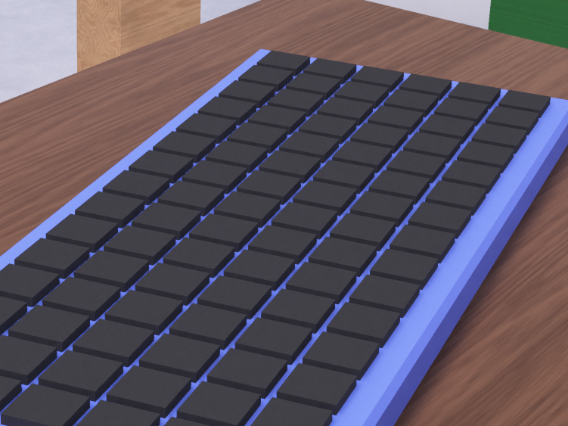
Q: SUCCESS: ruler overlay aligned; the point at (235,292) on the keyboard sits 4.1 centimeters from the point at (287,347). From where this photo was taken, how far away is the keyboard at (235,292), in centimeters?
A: About 57.9 centimeters
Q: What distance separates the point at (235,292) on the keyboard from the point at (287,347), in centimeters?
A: 4.1 centimeters
